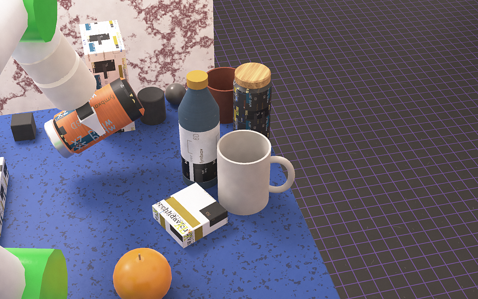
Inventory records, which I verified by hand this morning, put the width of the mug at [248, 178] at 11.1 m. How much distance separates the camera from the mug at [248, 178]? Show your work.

11.1 m can't be right, so I'll go by the picture.
Actual size ≈ 11.1 cm
Opposite edges: (217, 173), (294, 171)
Size in the image = √((294 - 217)² + (173 - 171)²) = 77 px
Focal length ≈ 630 px
Depth = focal length · actual size / size in the image = 630 · 11.1 / 77 = 90.8 cm
